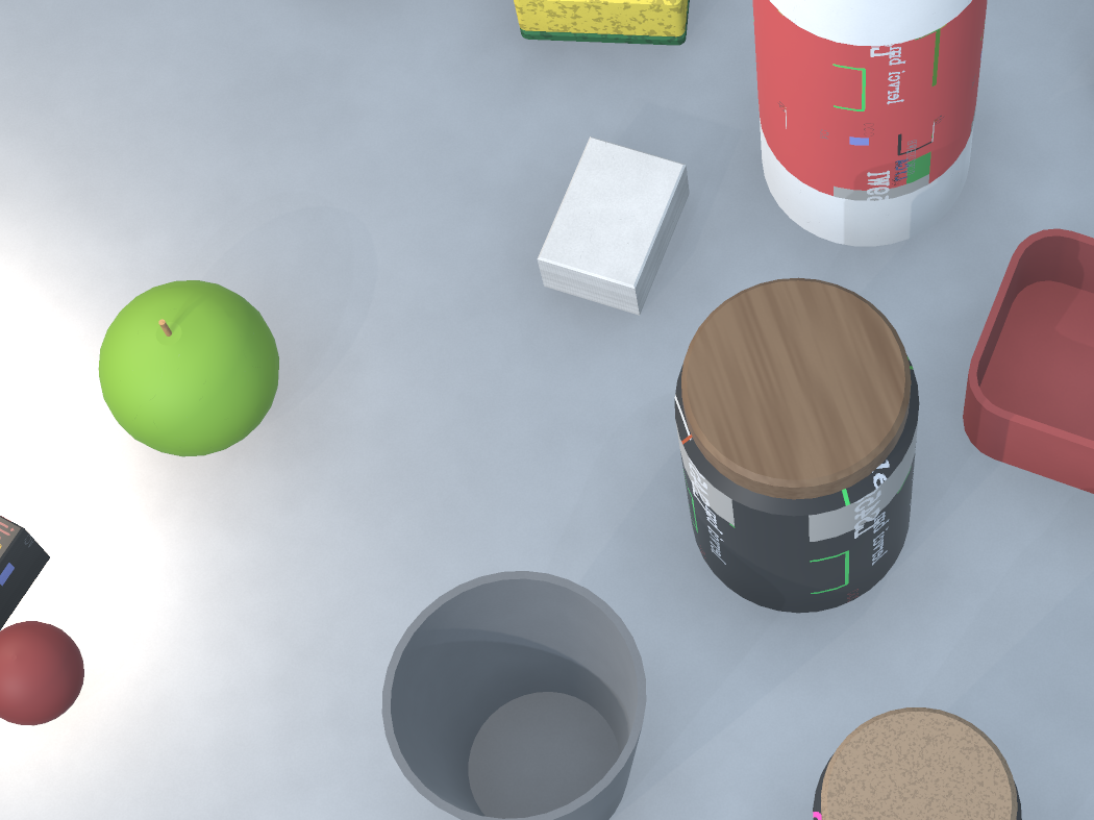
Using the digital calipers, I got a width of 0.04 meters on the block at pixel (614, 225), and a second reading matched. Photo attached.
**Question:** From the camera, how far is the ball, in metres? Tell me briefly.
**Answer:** The depth is 0.76 meters.

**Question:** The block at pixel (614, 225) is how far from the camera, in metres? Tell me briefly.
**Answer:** That's 0.83 meters.

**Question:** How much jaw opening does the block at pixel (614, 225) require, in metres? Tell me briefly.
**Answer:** The answer is 0.04 meters.

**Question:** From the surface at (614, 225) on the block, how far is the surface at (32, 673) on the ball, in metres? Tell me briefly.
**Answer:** I get 0.25 meters.

